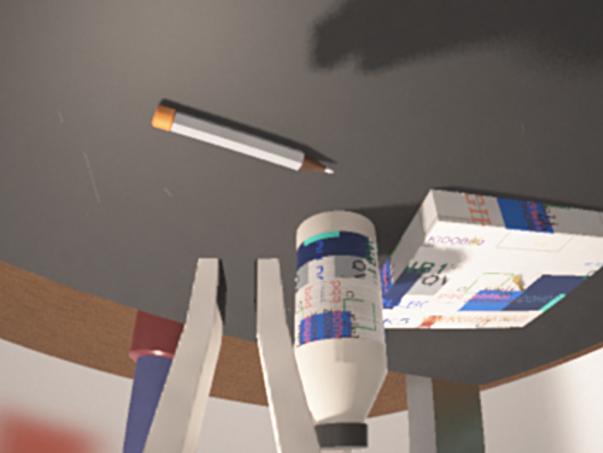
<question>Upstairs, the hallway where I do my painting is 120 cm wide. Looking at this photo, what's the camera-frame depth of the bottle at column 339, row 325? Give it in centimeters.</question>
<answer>About 21.8 cm</answer>
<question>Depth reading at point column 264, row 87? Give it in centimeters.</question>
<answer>About 18.3 cm</answer>
